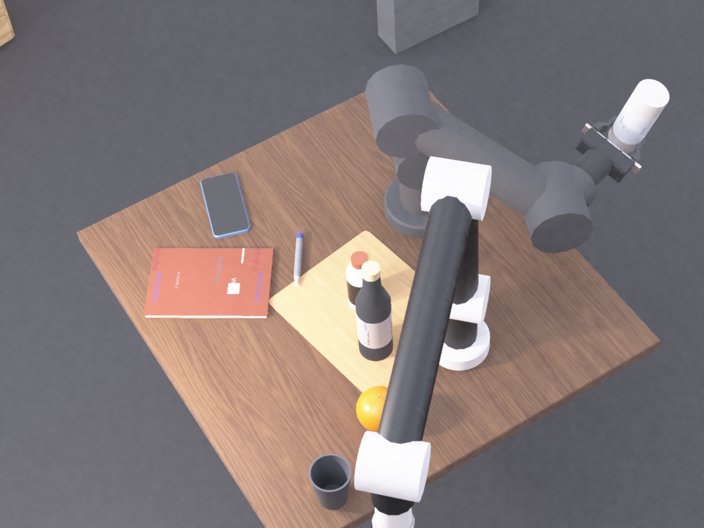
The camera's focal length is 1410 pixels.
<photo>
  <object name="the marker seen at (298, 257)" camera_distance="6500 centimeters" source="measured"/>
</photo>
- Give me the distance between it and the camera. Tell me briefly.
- That 6500 centimeters doesn't fit this picture. I'd estimate 257 centimeters.
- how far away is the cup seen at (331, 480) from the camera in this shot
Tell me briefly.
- Maybe 230 centimeters.
